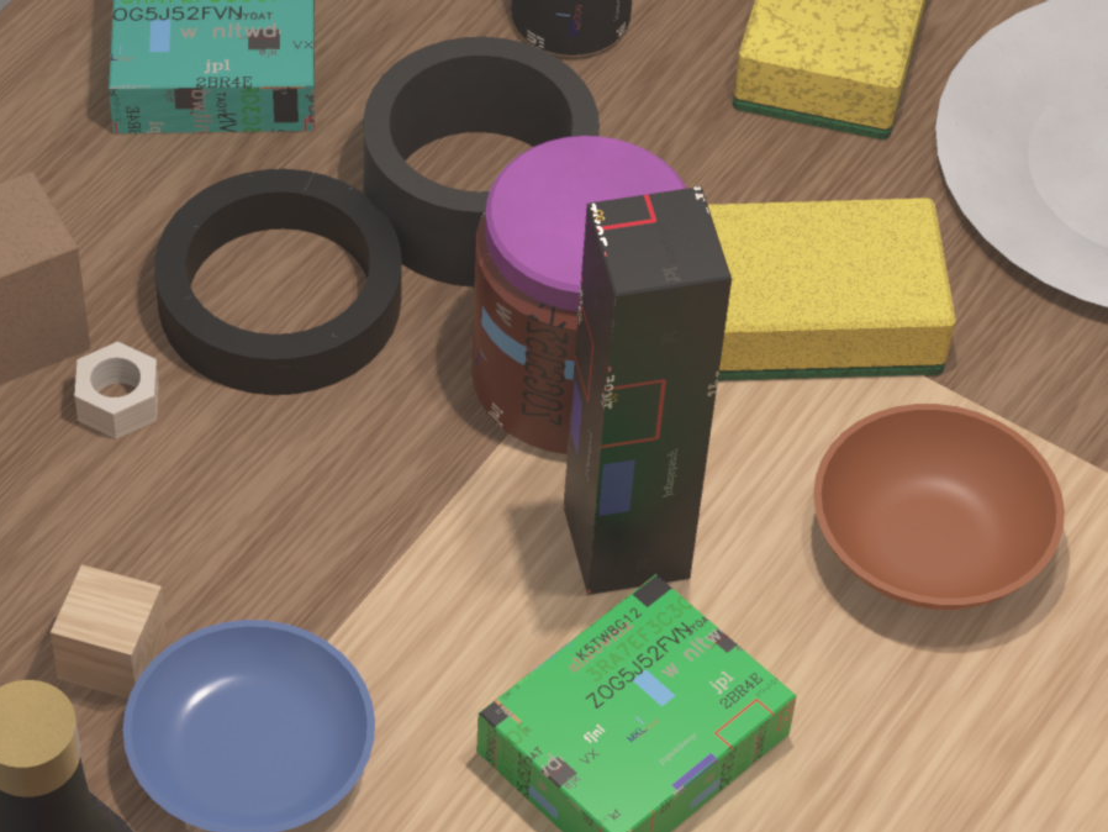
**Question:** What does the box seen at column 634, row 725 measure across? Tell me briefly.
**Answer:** About 97 mm across.

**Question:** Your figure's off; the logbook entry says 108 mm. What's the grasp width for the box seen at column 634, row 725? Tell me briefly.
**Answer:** 108 mm

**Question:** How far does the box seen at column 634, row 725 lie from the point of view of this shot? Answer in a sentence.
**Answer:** That's 1276 mm.

